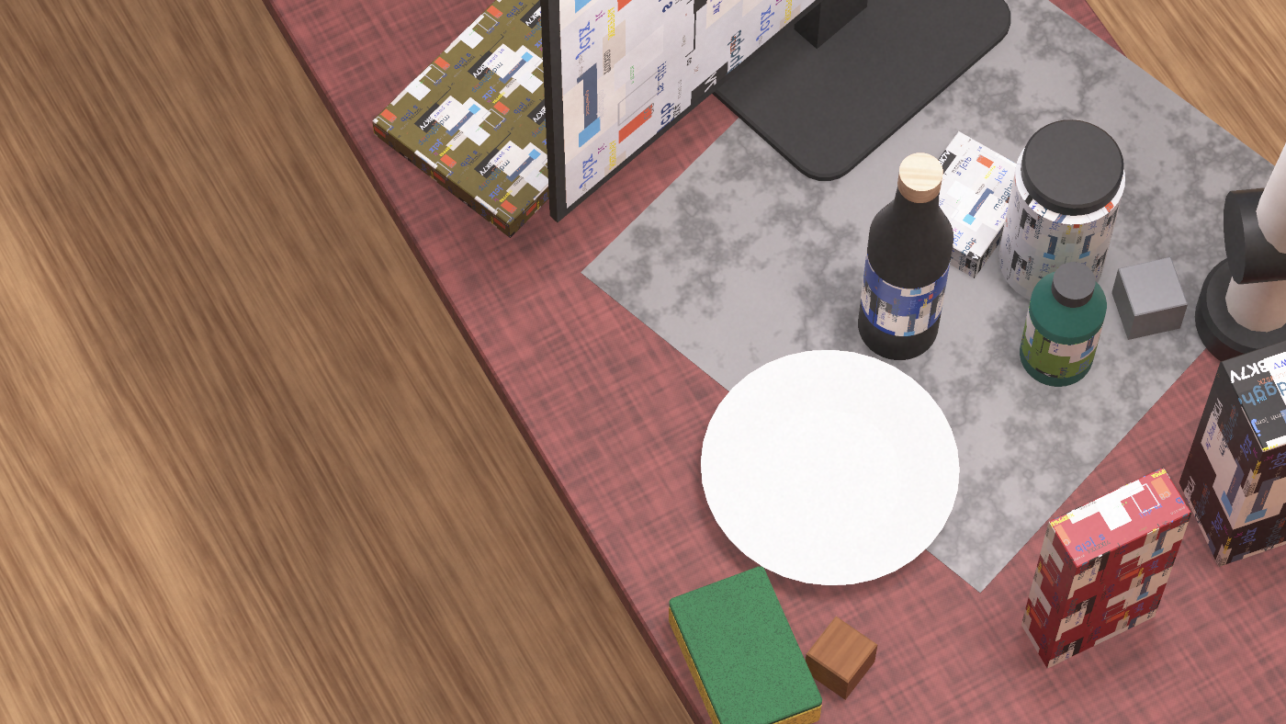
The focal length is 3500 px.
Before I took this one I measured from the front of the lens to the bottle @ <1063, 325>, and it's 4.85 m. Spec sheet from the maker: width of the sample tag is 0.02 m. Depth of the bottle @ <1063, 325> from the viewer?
4.85 m.

